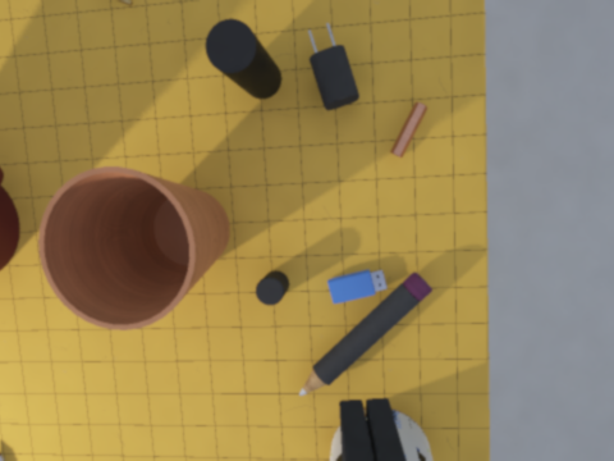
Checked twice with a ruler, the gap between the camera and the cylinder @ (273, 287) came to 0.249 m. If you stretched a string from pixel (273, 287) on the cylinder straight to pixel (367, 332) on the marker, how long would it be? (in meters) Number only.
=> 0.06
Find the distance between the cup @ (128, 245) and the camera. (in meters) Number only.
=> 0.248
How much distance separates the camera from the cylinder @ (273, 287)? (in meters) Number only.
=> 0.249
